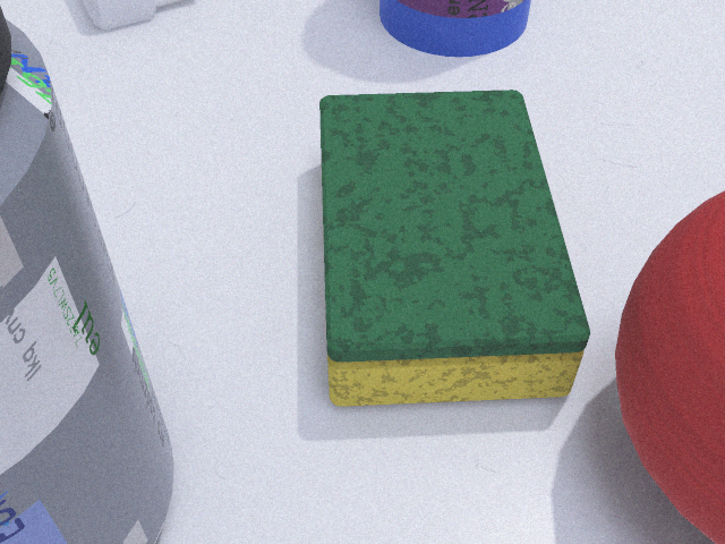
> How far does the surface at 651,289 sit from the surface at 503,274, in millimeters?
I'd say 42 mm.
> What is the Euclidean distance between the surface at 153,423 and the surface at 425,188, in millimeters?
88 mm
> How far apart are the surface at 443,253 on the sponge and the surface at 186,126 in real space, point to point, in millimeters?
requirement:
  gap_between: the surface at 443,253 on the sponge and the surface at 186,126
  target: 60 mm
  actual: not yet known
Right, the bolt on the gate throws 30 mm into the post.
108 mm or so.
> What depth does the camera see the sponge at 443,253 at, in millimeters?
Looks like 194 mm.
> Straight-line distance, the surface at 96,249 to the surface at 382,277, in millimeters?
That's roughly 77 mm.
